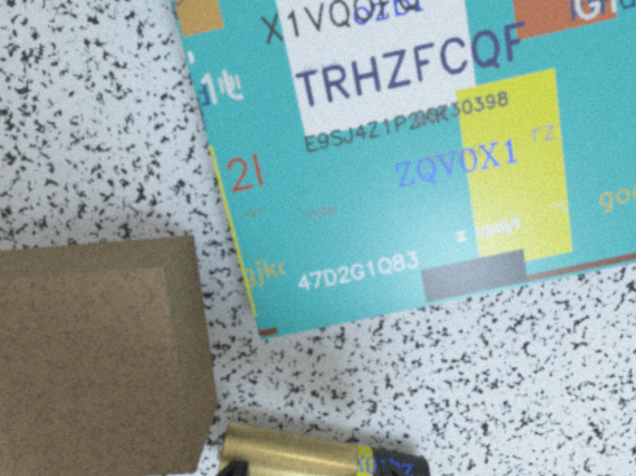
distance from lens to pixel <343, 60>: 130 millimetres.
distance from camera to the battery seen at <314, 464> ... 155 millimetres
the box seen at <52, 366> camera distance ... 125 millimetres
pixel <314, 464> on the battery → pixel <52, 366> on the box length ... 79 millimetres
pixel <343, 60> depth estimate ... 130 millimetres
